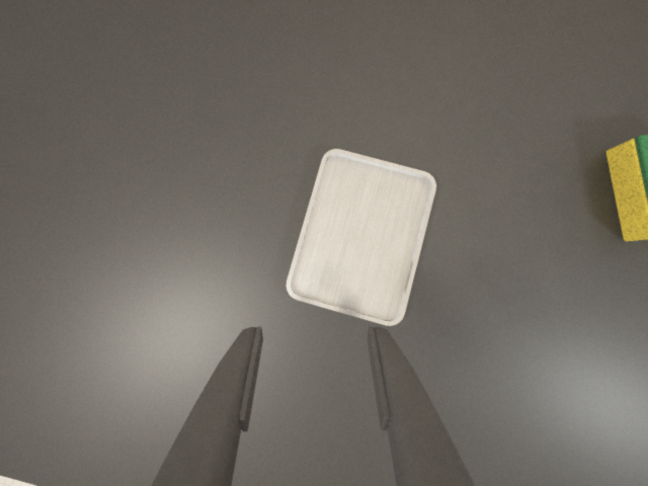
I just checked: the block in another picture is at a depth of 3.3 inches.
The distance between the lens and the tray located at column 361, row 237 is 12.6 inches.
